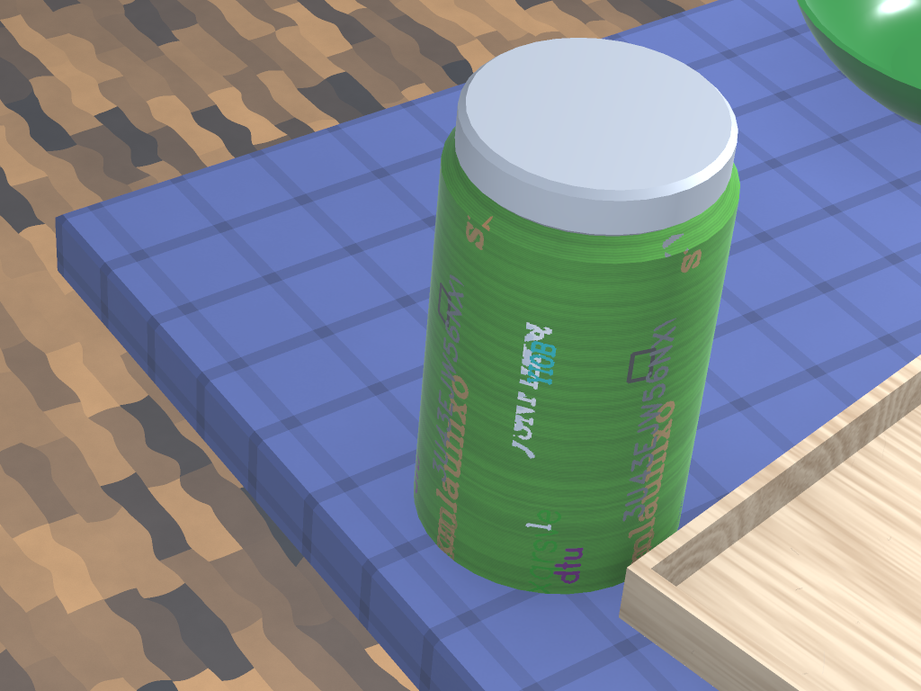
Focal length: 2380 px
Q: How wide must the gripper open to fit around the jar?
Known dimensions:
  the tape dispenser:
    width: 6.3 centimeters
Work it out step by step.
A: Depth: about 66.8 cm
Endpoints: (429, 304), (714, 328)
Span in pixels = sqrt((714 - 429)^2 + (328 - 304)^2) = 286 px
Physical span = depth * span in pixels / focal length = 66.8 * 286 / 2380 = 8.0 cm
